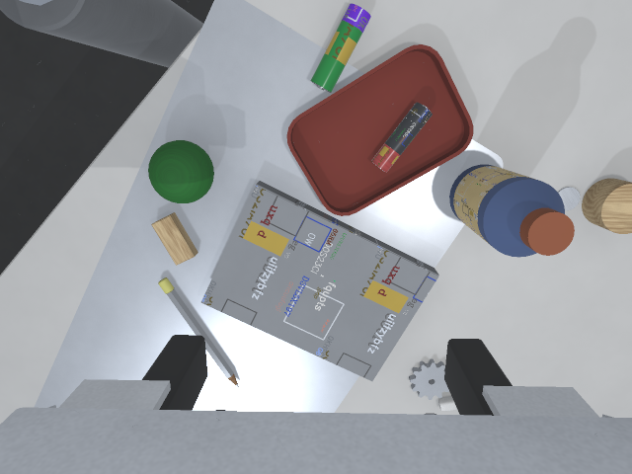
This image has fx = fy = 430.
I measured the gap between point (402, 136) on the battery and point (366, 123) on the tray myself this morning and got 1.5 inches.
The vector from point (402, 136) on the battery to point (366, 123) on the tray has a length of 1.5 inches.
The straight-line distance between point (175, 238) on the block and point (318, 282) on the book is 6 inches.
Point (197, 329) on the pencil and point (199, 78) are 10.2 inches apart.
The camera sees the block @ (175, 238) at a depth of 17 inches.
